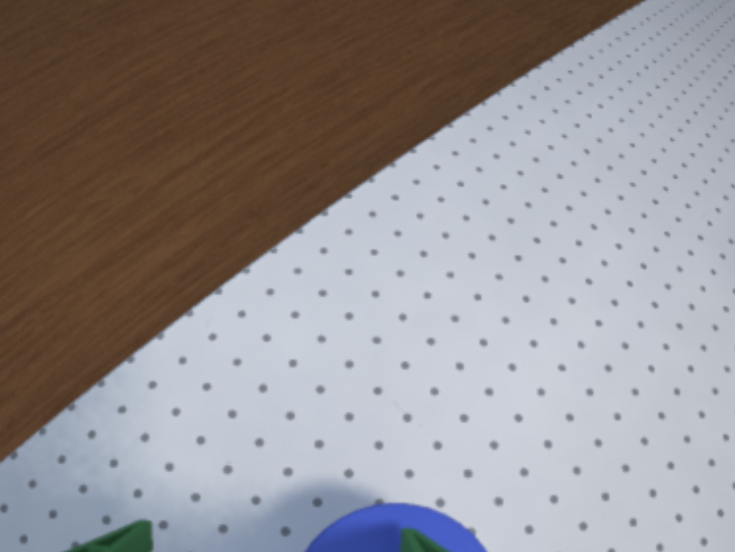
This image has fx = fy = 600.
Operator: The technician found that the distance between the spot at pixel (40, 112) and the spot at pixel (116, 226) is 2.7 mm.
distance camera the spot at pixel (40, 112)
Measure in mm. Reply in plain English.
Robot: Depth: 1632 mm.
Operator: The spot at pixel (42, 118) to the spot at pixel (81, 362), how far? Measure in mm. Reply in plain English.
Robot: Roughly 900 mm.
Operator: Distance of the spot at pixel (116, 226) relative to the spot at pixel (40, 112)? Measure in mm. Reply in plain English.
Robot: I think there's been a mix-up: it looks like 616 mm, not 2.7 mm.
